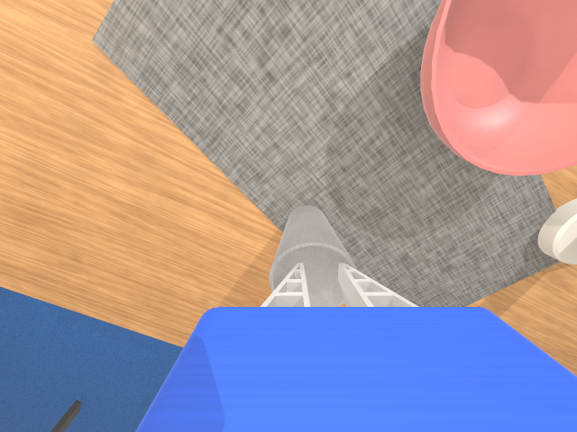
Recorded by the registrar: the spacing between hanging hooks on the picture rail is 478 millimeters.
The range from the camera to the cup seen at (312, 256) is 246 millimeters.
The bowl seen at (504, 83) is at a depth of 203 millimeters.
